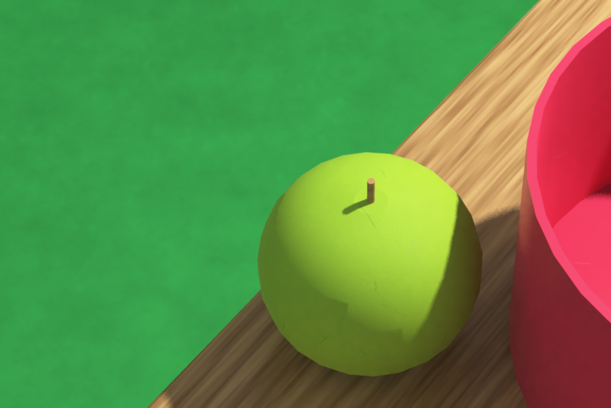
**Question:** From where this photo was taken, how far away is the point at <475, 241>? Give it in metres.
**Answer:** 0.5 m.

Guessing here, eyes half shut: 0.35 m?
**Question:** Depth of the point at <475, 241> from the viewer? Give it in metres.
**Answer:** 0.5 m.

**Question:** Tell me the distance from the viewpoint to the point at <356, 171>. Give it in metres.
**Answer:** 0.5 m.

